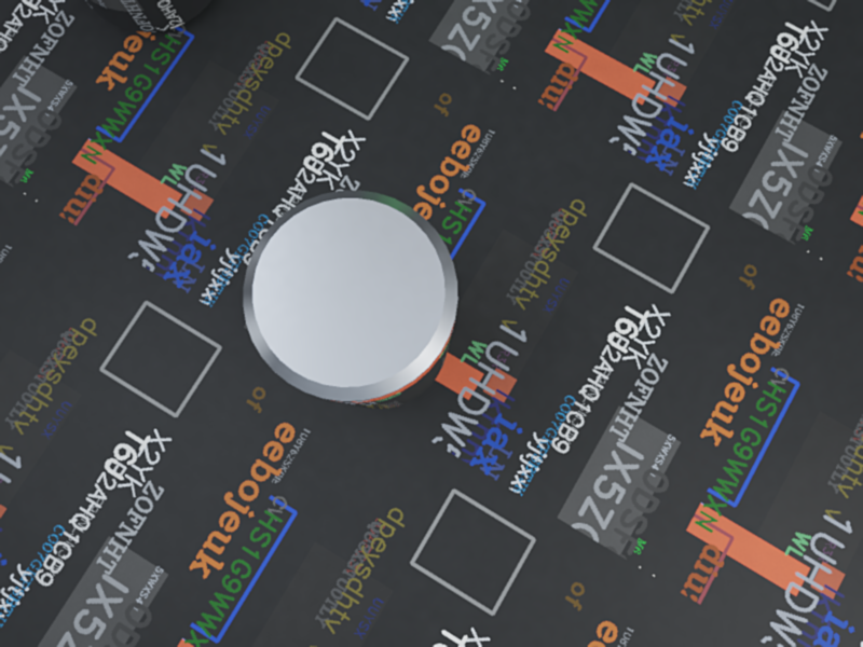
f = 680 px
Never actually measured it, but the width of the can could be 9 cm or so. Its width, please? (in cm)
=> 6
